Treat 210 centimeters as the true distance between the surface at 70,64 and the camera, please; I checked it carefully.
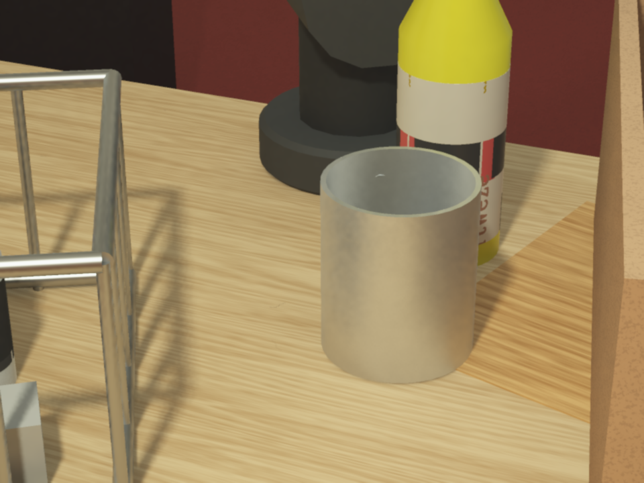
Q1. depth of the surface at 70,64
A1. 210 centimeters

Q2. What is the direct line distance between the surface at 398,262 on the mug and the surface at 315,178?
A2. approximately 18.9 centimeters

